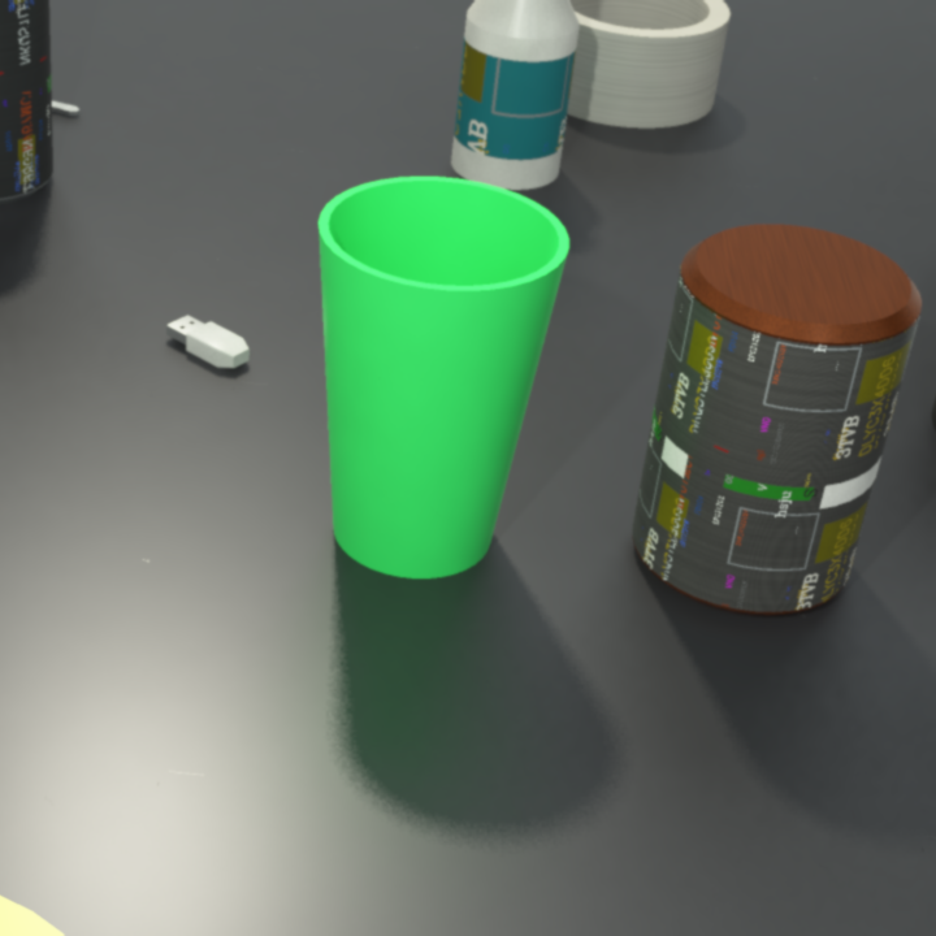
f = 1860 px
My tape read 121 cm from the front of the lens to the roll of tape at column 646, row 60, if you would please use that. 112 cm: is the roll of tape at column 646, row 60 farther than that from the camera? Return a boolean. true
